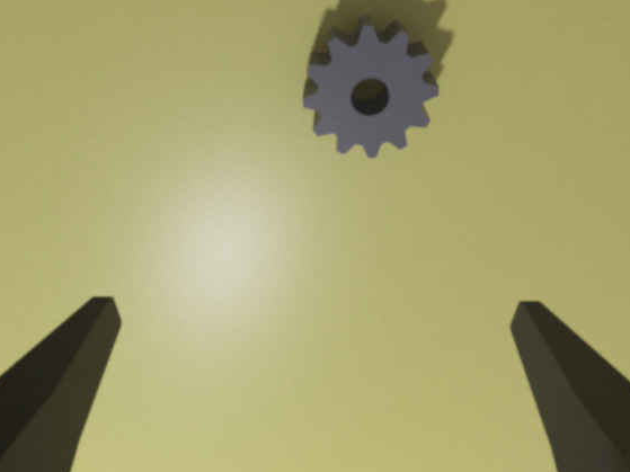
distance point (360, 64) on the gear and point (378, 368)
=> roughly 19.3 centimeters
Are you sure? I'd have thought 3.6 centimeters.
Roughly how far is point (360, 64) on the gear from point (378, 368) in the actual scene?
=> roughly 19.3 centimeters
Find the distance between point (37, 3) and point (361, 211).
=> roughly 15.4 centimeters
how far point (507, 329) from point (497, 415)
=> roughly 8.5 centimeters
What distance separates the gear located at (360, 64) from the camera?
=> roughly 16.5 centimeters
